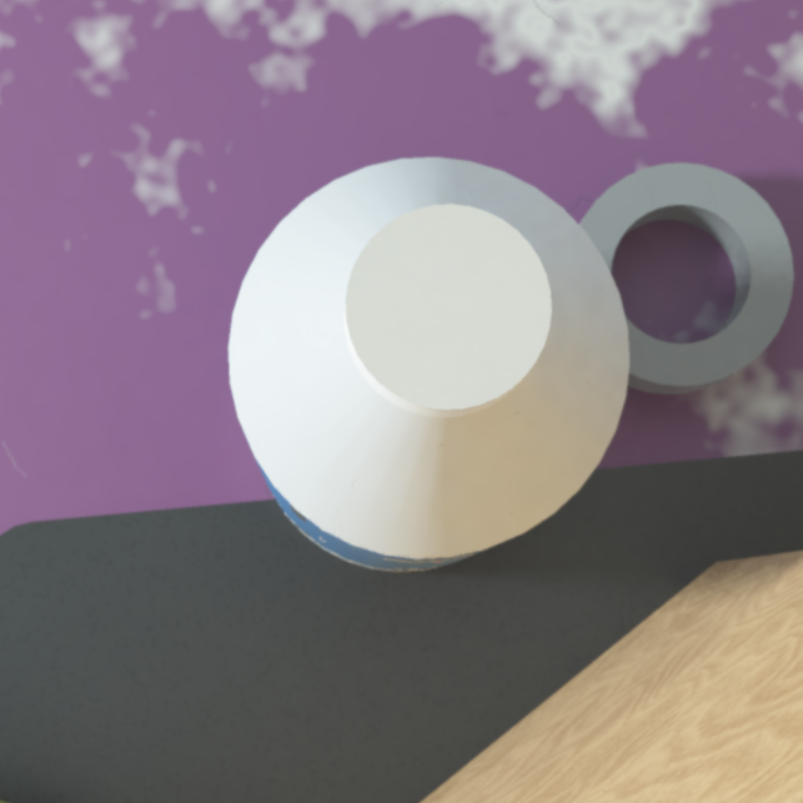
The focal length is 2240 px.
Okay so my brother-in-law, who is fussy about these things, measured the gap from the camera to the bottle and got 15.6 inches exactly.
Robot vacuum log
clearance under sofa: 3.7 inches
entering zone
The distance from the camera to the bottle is 15.6 inches.
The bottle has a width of 3.3 inches.
